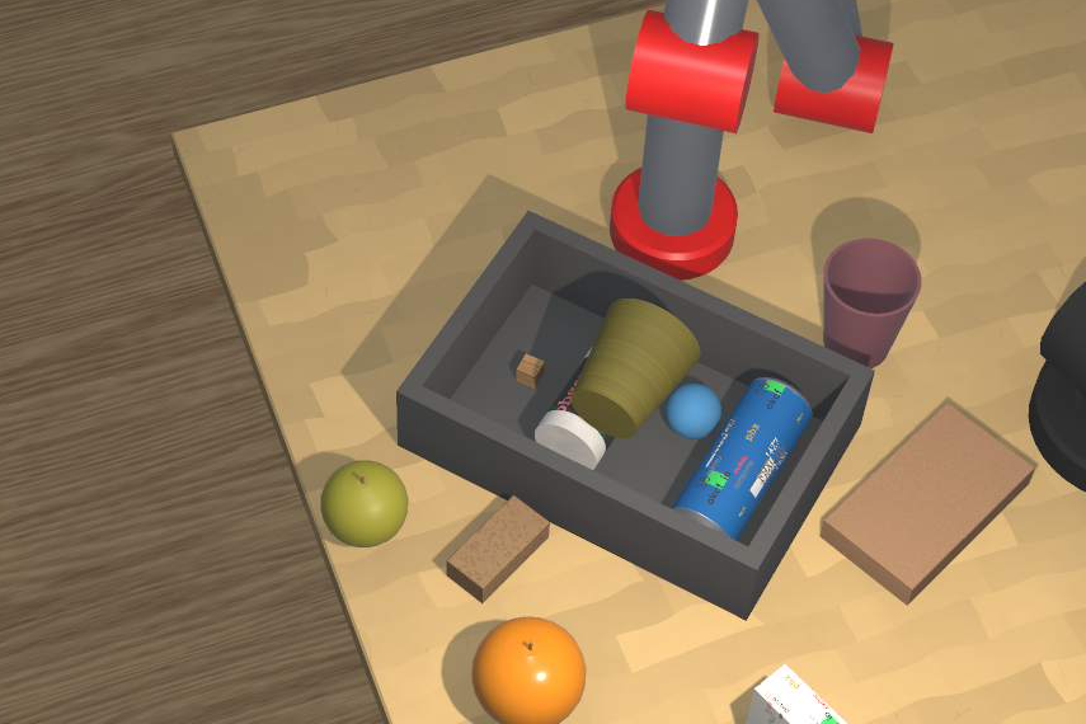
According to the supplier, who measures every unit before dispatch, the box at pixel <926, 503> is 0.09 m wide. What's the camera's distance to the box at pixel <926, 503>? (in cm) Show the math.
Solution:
Physical span = 9.0 cm (from the question)
Edges: (886, 461), (968, 543)
Span in the image = √((968 - 886)² + (543 - 461)²) = 116 px
Focal length ≈ 2390 px
Distance from the camera = focal length × physical span / span in the image = 2390 × 9.0 / 116 = 185.4 cm
